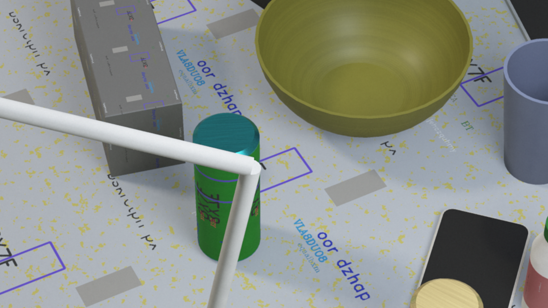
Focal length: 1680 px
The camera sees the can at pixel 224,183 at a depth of 1.322 meters.
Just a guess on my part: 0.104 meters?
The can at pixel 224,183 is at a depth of 1.322 meters.
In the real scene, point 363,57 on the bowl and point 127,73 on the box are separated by 0.241 meters, point to point.
